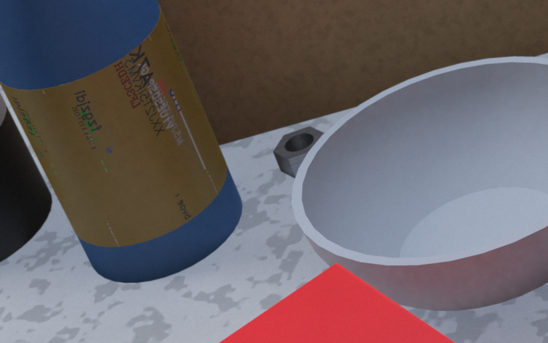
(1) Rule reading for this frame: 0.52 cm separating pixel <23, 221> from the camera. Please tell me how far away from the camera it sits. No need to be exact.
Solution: 0.52 cm can't be right. It looks like about 0.52 m.
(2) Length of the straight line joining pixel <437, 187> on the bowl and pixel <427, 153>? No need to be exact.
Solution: 0.01 m
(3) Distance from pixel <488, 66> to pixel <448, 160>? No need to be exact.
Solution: 0.03 m
